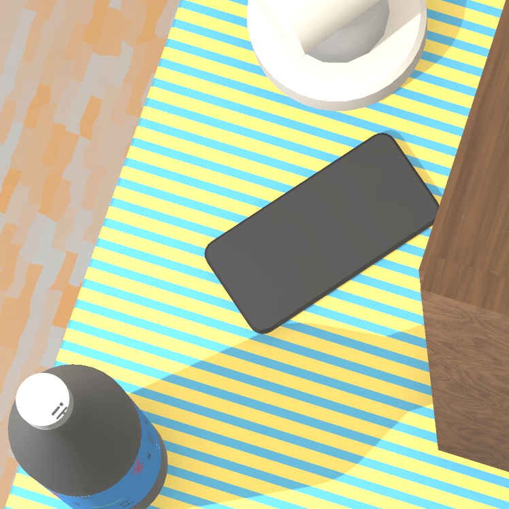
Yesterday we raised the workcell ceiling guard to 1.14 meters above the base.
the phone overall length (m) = 0.15
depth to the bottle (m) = 1.67
